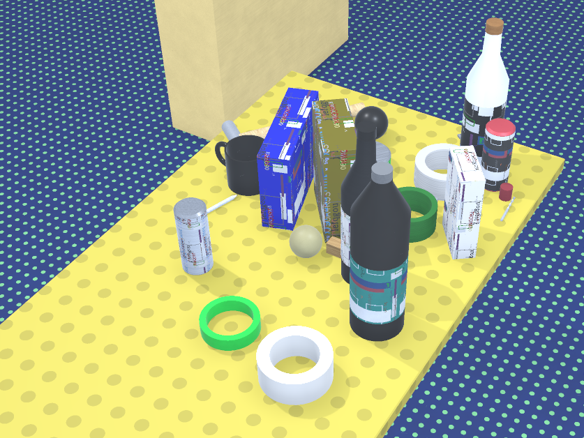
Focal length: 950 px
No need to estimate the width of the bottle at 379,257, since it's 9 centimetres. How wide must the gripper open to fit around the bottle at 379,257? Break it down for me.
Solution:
Real size = 9.0 cm, as given
So the width is 9.0 cm.
